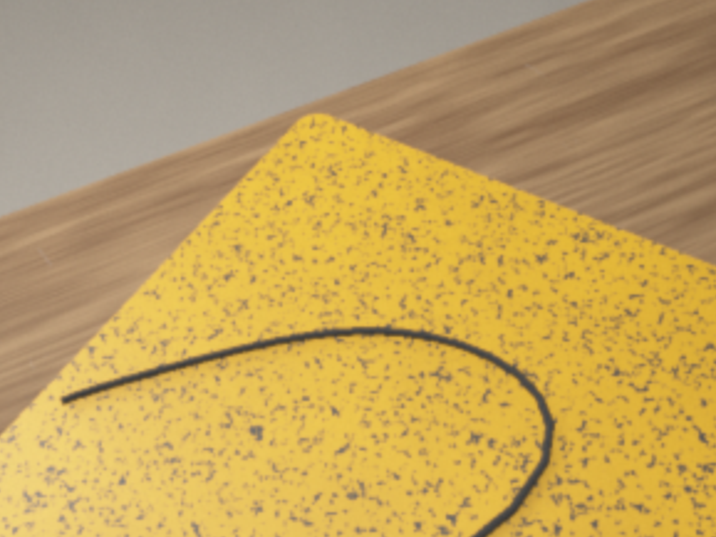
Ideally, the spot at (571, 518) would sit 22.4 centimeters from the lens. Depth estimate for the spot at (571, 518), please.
It's about 27.3 centimeters away.
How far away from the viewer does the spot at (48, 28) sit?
Looks like 200 centimeters.
